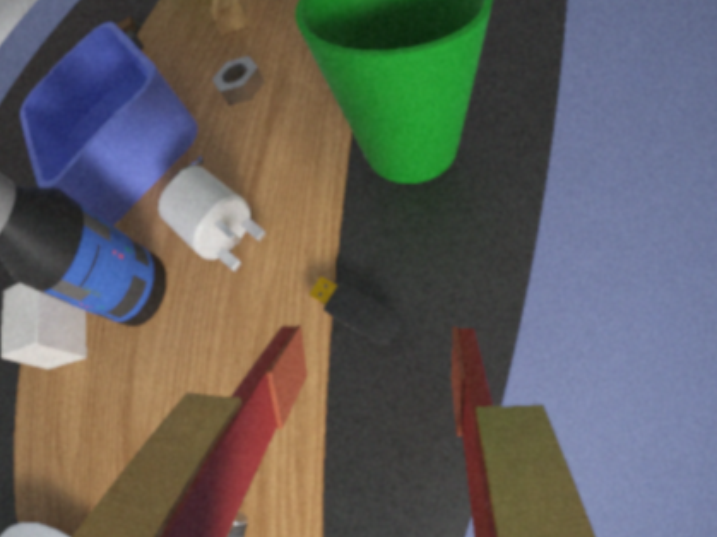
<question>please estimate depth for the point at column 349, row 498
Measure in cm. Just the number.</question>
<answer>19</answer>
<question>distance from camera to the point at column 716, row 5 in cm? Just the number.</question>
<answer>131.6</answer>
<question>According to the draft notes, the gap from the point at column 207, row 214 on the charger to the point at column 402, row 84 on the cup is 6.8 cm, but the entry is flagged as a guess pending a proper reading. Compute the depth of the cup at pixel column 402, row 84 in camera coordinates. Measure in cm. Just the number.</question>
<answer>15</answer>
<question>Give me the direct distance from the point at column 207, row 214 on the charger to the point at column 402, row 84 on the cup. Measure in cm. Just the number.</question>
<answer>12.3</answer>
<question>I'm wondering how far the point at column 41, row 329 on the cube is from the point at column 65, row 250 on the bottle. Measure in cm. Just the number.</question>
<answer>8.5</answer>
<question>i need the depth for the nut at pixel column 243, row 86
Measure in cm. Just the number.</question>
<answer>27.3</answer>
